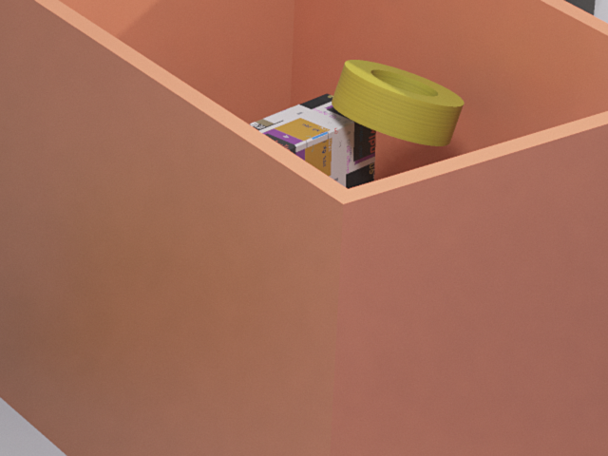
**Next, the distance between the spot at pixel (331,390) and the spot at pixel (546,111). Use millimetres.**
approximately 217 mm

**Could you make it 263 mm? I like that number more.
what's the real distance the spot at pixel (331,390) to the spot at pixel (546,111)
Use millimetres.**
approximately 217 mm

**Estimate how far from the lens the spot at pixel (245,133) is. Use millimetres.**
approximately 1052 mm

